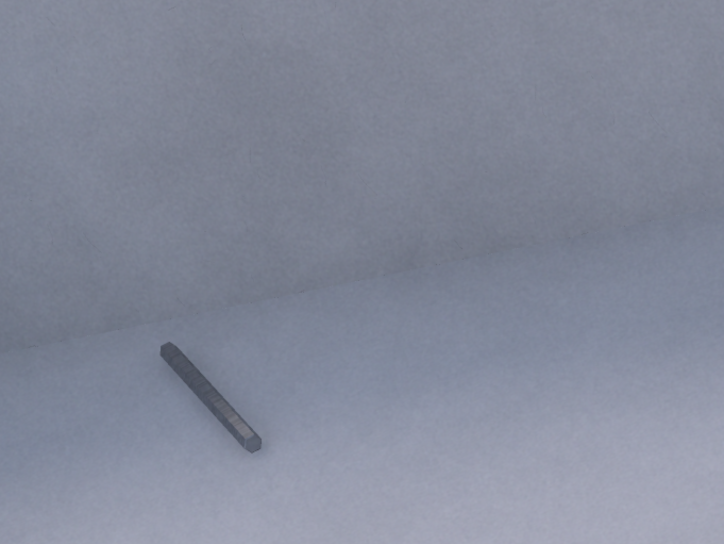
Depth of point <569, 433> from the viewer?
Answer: 0.887 m
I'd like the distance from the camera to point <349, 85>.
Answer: 0.954 m
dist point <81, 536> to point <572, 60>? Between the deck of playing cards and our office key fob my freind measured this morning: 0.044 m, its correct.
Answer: 0.106 m
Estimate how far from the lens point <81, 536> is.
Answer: 0.926 m
